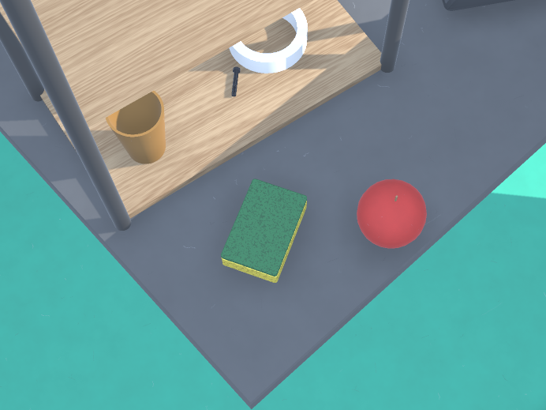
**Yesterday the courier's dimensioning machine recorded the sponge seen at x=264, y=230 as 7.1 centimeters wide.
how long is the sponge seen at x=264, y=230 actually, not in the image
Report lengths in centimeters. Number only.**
11

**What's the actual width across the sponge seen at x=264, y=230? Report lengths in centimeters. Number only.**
7.1

